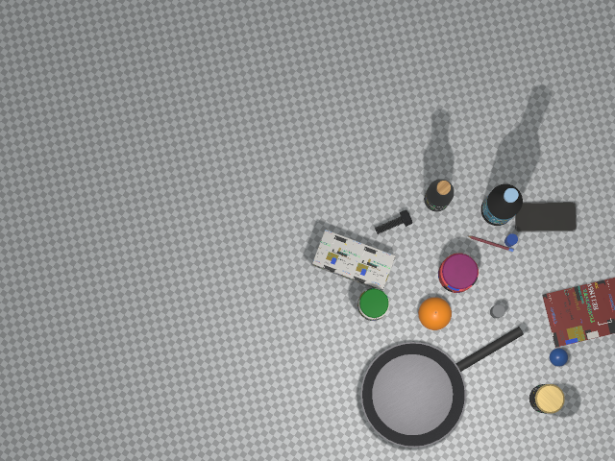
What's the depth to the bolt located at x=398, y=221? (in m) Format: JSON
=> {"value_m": 4.03}
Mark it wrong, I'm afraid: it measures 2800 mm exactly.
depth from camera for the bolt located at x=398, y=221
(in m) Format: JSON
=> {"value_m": 2.8}
